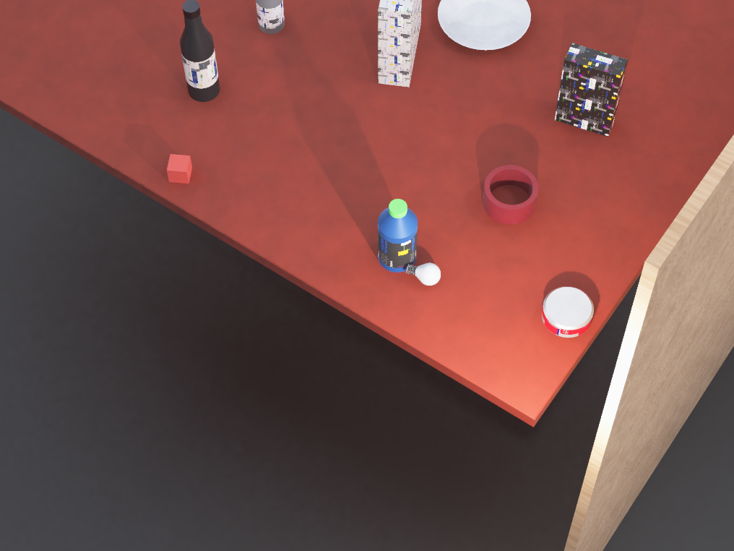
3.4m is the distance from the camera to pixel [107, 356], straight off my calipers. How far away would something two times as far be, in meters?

6.8m

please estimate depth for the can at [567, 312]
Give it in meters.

2.49m

